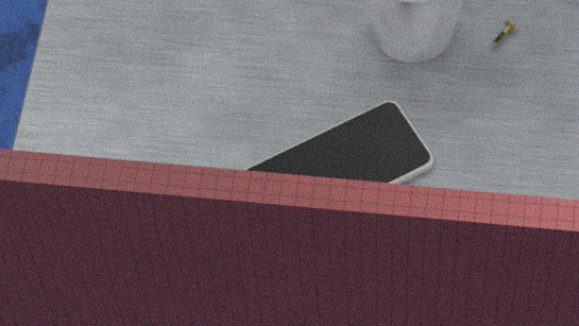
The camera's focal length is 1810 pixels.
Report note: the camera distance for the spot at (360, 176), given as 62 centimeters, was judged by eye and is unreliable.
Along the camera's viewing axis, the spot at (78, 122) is 143 centimeters out.
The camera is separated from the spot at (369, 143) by 140 centimeters.
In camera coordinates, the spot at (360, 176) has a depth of 139 centimeters.
